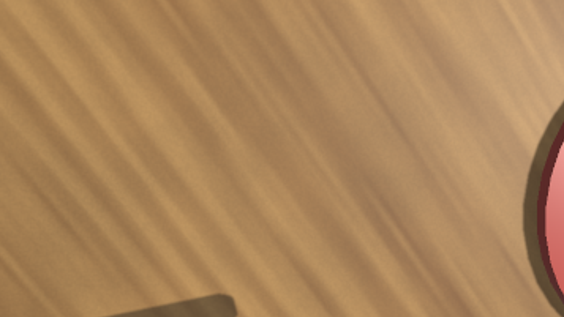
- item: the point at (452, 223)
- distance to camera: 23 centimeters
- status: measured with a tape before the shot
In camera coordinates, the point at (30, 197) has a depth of 19 centimeters.
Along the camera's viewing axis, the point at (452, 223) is 23 centimeters out.
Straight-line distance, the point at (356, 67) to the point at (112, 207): 8 centimeters.
